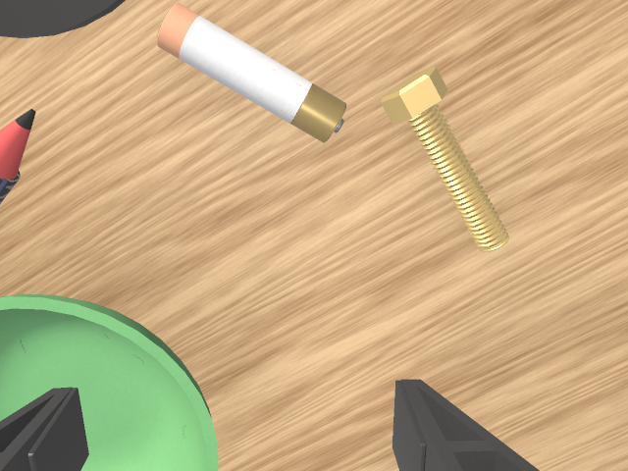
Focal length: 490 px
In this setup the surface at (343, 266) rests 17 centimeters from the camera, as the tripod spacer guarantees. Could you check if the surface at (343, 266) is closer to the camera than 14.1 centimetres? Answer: no
